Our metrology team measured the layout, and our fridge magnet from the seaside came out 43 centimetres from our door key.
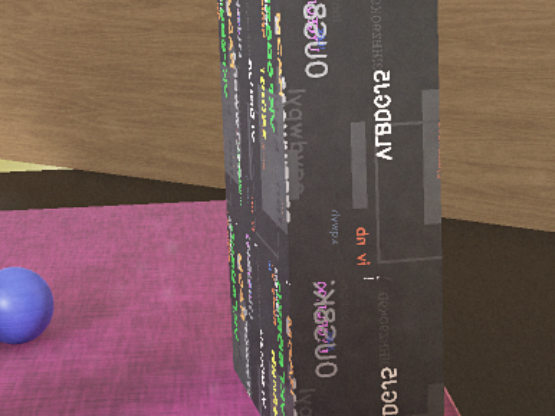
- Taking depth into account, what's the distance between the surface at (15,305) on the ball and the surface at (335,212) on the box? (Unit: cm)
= 25.6
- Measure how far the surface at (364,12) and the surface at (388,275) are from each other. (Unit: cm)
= 10
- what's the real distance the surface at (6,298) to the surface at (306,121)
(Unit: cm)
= 26.7
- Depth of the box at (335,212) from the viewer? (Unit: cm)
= 56.1
